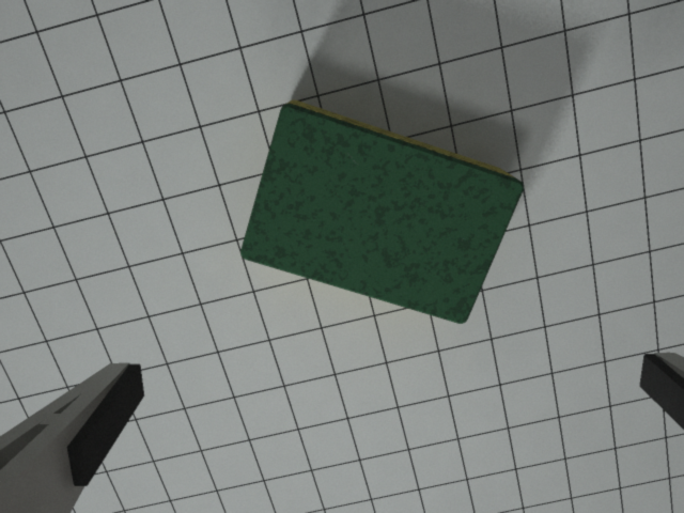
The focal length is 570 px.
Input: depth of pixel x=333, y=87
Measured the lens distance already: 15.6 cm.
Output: 15.6 cm.
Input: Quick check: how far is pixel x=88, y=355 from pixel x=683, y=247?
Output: Roughly 18.5 cm.
